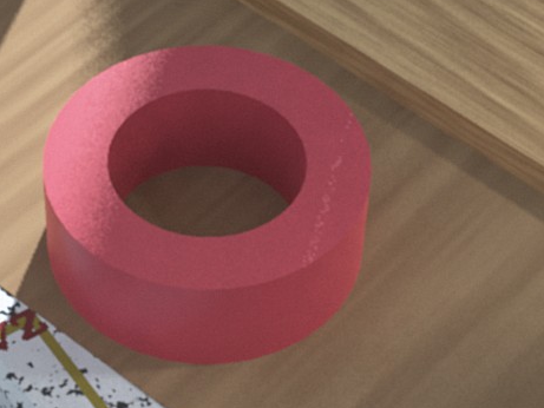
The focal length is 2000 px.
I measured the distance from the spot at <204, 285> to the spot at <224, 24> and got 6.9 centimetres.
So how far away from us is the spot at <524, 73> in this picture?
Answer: 30.7 centimetres
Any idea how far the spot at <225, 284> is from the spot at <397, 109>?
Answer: 5.8 centimetres
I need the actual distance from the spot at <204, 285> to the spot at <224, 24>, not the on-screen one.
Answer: 6.9 centimetres
